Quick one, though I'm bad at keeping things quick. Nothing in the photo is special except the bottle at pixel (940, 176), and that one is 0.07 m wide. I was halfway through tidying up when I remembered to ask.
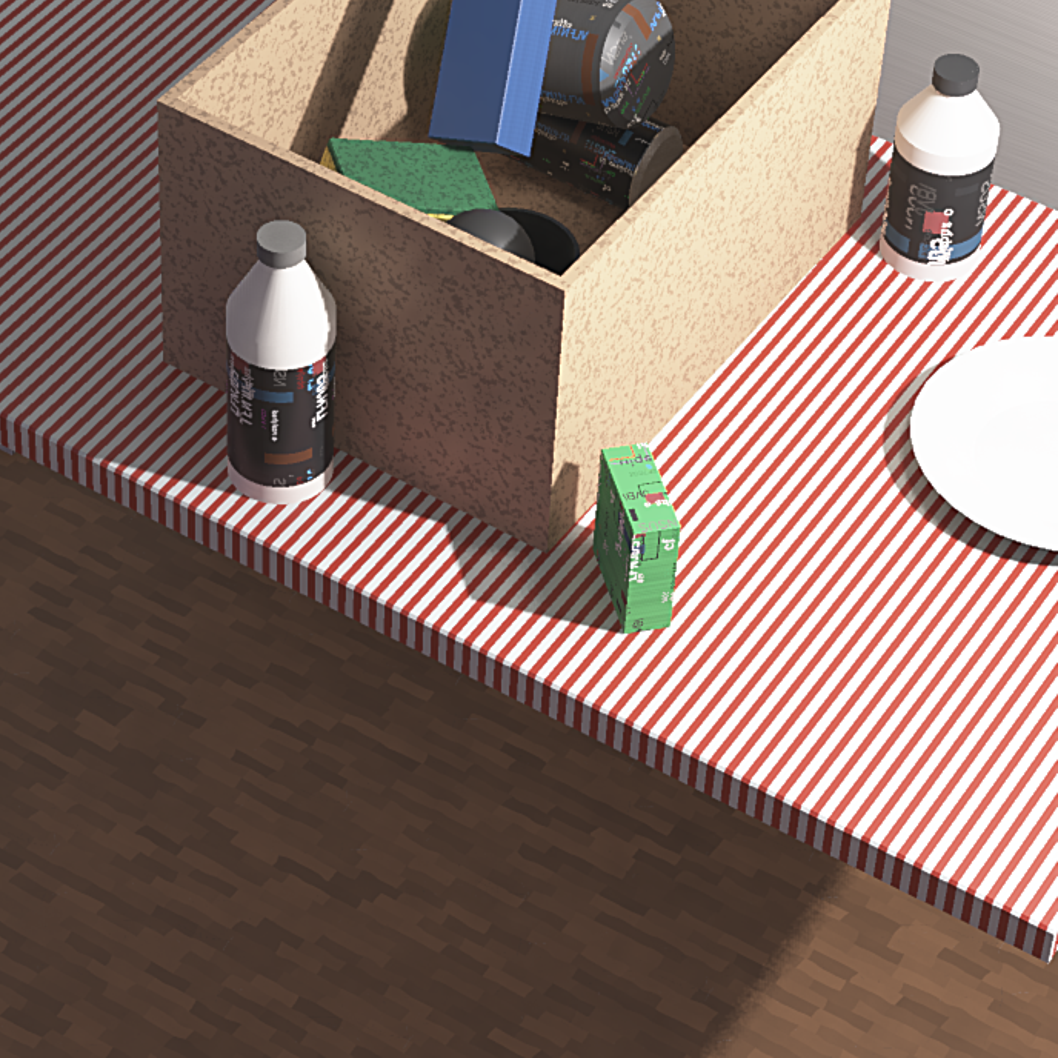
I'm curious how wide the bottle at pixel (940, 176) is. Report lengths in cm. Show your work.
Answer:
True span = 7.0 cm, as given
There's nothing to calculate: the width is 7.0 cm.
